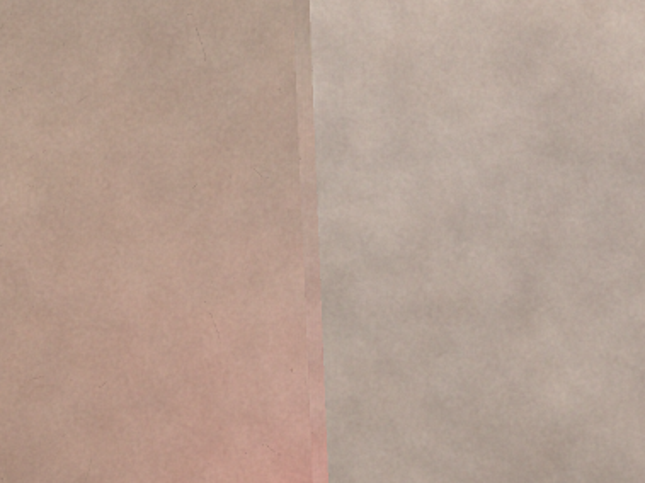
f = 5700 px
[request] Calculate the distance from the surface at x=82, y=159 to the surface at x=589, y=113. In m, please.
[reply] 0.57 metres.
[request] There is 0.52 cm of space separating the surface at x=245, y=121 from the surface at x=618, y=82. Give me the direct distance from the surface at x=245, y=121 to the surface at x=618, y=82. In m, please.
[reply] It looks closer to 0.52 metres, so I'd double-check that 0.52 cm.
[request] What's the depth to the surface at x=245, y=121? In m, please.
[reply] 1.52 metres.
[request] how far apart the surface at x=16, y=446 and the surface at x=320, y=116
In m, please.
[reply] 0.57 metres.
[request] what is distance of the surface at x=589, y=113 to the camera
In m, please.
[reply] 2.03 metres.
